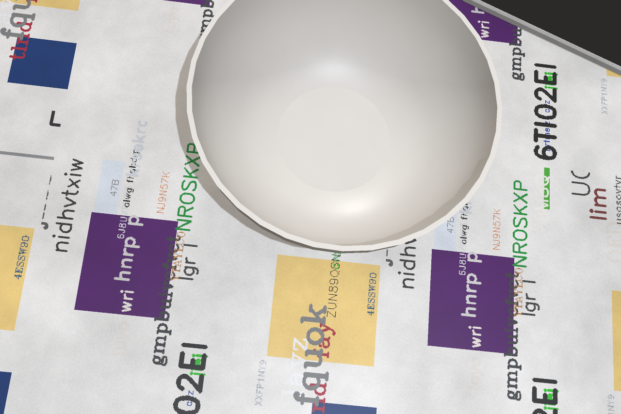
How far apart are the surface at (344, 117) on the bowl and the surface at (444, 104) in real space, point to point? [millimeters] roughly 66mm
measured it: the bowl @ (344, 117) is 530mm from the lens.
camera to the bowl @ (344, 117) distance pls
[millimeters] It's 530mm.
